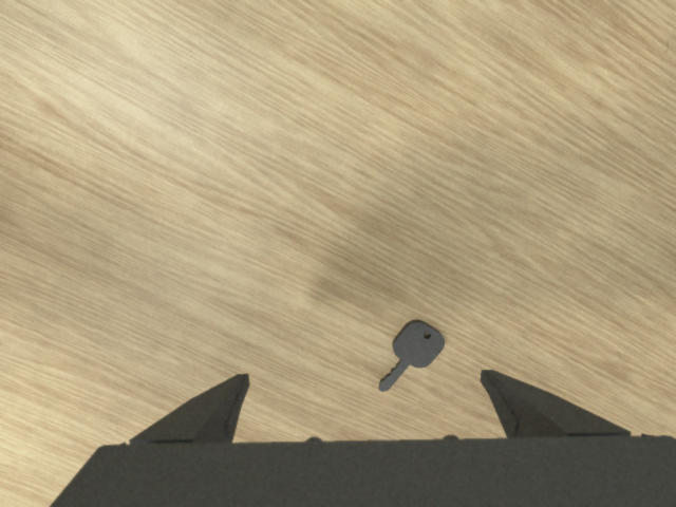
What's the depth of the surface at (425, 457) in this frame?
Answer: 7.1 cm.
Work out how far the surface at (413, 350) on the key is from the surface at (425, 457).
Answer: 11.3 cm.
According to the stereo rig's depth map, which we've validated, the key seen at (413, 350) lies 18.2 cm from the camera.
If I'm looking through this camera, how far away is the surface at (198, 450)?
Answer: 7.4 cm.
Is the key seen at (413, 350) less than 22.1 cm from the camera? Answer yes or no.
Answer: Yes.
